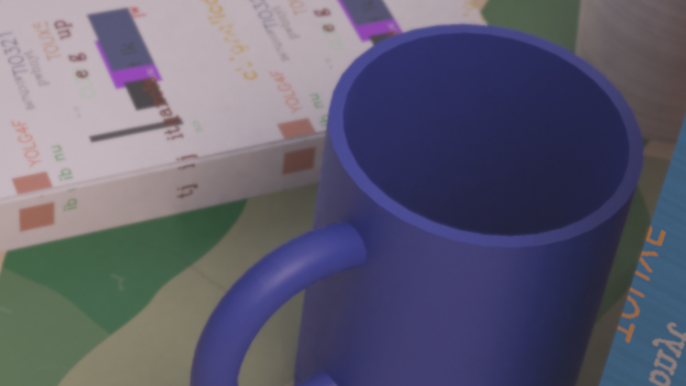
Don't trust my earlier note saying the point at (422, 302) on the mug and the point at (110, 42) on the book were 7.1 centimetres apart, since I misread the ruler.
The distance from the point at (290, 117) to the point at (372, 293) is 10.7 centimetres.
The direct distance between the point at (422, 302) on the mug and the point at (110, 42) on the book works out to 15.3 centimetres.
